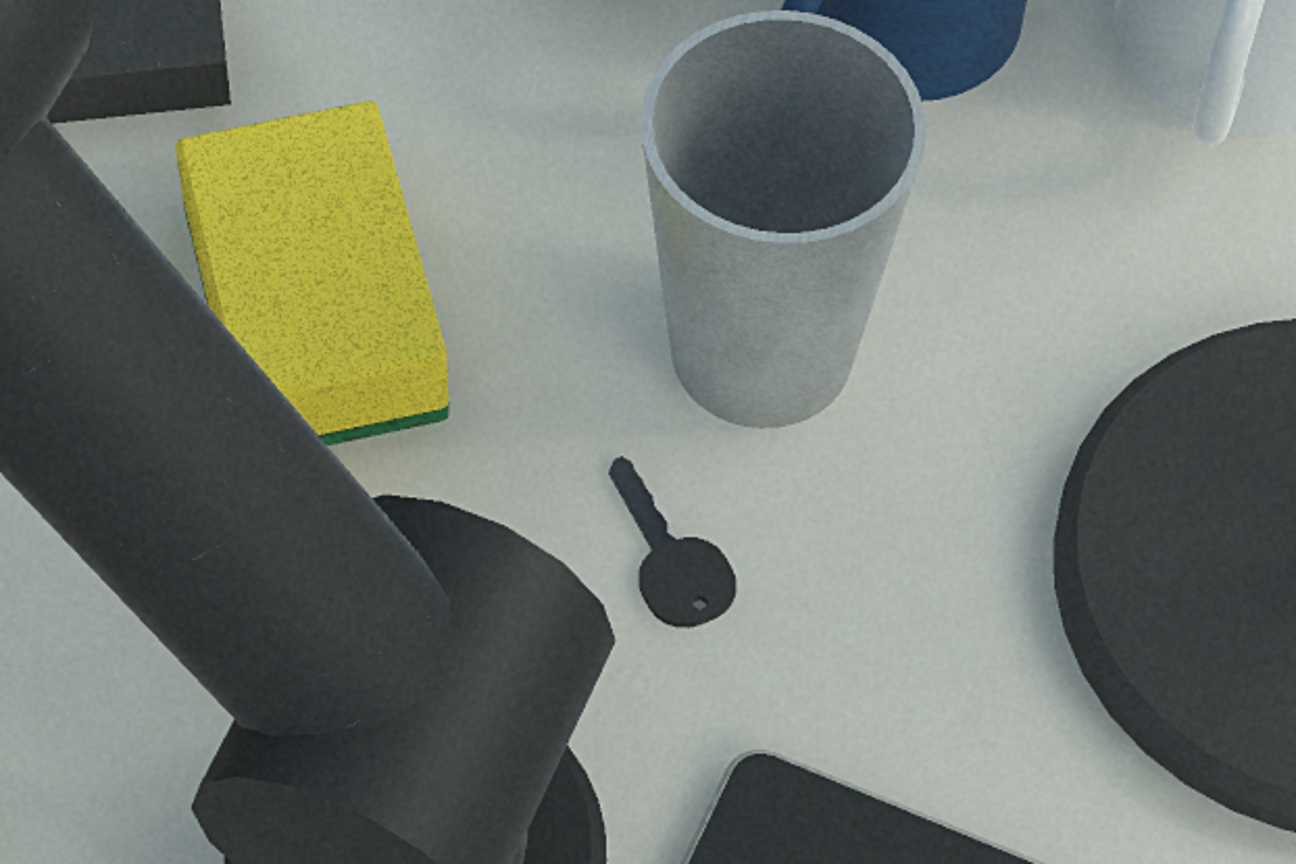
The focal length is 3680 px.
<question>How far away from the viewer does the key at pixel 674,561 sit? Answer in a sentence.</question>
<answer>I'd estimate 101.6cm.</answer>
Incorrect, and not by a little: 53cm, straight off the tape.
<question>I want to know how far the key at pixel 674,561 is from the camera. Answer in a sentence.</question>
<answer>The camera is 53cm from the key at pixel 674,561.</answer>
